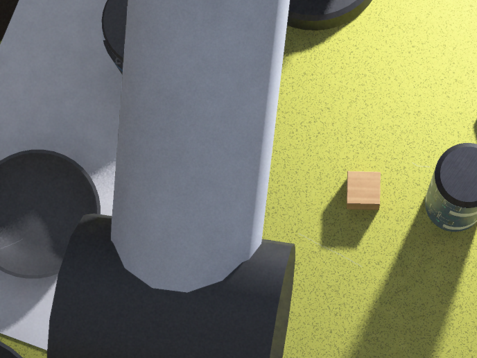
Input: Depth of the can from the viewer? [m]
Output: 0.953 metres
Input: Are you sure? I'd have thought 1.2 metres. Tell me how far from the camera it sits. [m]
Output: 0.953 metres
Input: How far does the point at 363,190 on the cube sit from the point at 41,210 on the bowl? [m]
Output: 0.291 metres
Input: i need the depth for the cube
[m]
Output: 1.058 metres
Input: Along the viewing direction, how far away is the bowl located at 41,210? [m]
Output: 1.079 metres
